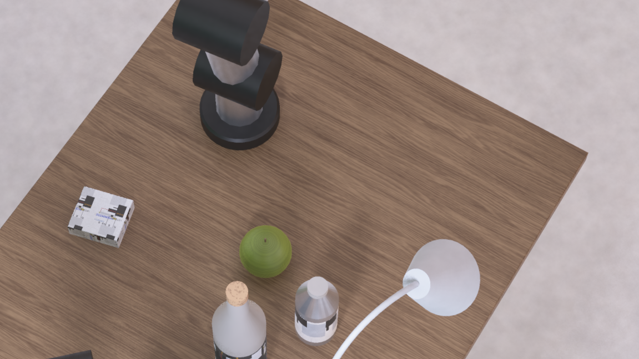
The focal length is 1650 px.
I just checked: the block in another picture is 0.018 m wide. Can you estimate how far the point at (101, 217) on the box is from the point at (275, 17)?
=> My estimate is 0.47 m.
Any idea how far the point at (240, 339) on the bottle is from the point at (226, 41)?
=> Looks like 0.41 m.
